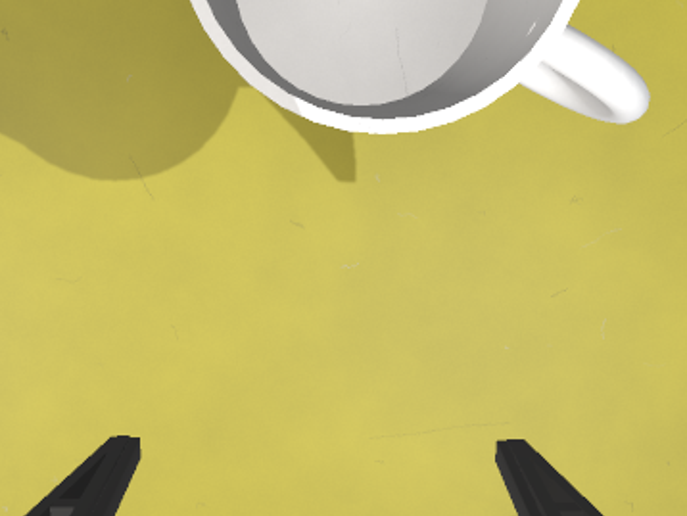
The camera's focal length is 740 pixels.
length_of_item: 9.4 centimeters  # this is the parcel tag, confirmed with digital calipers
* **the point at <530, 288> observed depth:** 25.3 centimeters
